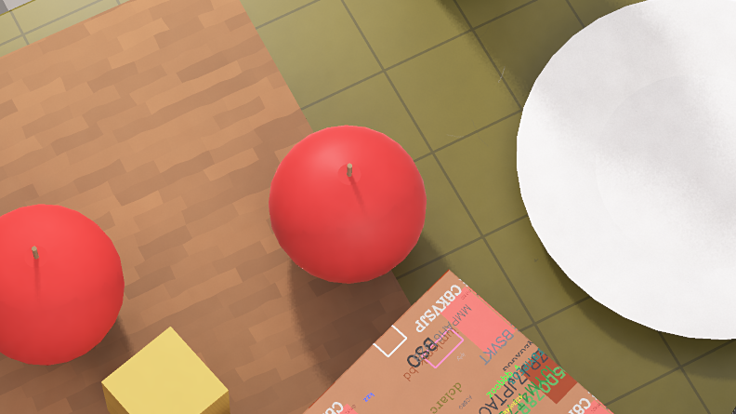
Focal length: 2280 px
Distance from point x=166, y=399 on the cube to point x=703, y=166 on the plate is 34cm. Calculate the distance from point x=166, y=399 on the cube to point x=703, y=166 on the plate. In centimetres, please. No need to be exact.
34
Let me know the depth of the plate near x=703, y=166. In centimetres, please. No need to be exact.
130
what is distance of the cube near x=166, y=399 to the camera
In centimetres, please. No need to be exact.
119
